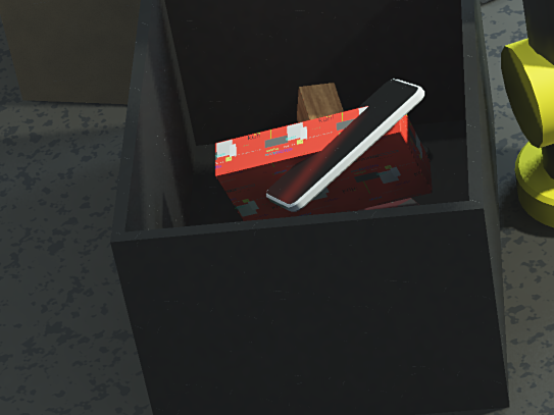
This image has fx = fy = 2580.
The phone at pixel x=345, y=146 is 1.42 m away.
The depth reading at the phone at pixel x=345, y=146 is 1.42 m.
